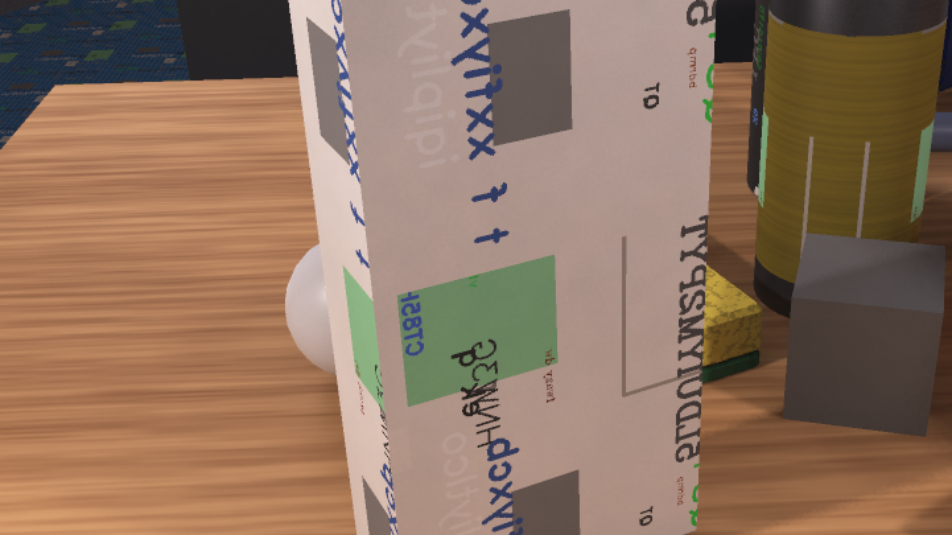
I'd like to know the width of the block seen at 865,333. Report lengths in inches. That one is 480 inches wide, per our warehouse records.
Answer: I think there's been a mix-up: it looks like 1.8 inches, not 480 inches.
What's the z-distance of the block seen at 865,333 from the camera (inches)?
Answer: 16.1 inches.
